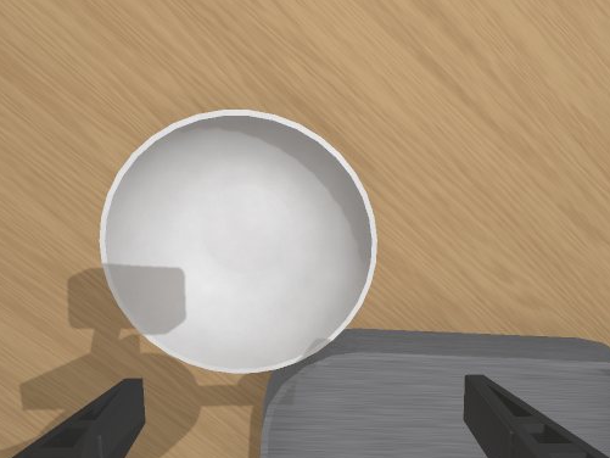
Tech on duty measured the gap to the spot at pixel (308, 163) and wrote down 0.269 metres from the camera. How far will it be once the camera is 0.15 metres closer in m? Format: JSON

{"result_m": 0.119}

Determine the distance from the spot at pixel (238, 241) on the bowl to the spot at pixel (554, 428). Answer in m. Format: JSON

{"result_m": 0.227}

